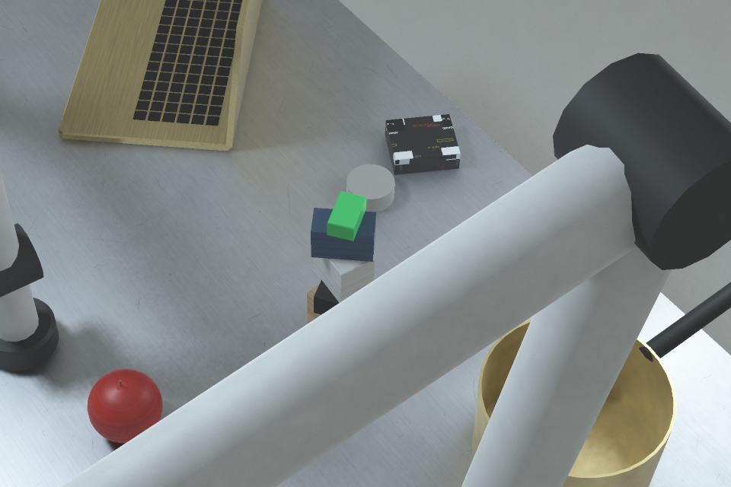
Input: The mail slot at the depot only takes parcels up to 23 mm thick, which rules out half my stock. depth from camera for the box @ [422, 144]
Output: 1720 mm
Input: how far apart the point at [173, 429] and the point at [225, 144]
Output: 967 mm
